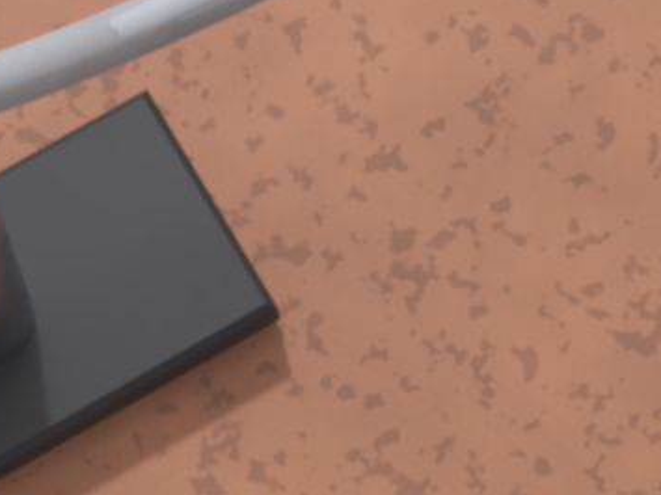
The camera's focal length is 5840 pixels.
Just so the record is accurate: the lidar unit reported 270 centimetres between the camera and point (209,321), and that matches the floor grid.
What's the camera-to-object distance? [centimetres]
270 centimetres
